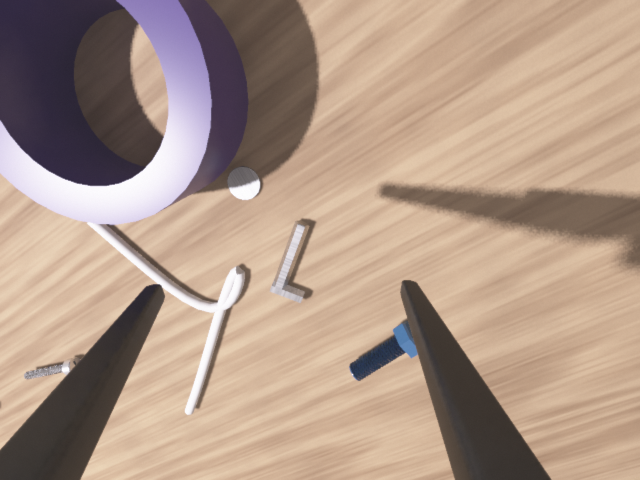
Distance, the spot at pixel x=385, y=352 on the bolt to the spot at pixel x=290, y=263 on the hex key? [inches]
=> 3
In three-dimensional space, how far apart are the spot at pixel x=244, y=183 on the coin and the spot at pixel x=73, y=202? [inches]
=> 3.1
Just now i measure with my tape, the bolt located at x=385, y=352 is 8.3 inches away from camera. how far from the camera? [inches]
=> 8.3
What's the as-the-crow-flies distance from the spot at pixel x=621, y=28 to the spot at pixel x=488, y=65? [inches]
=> 2.1
